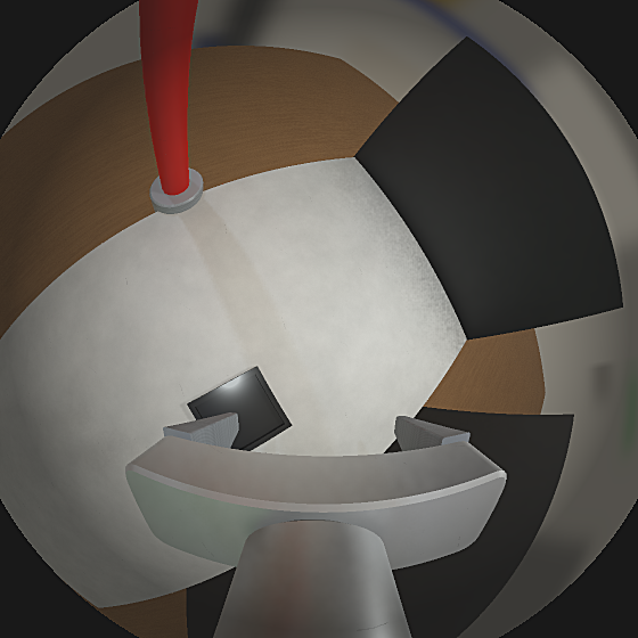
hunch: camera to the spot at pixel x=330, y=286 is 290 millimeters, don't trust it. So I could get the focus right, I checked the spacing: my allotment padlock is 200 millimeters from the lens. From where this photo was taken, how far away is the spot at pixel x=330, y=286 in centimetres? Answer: 35.8
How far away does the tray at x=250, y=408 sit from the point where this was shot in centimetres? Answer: 27.2
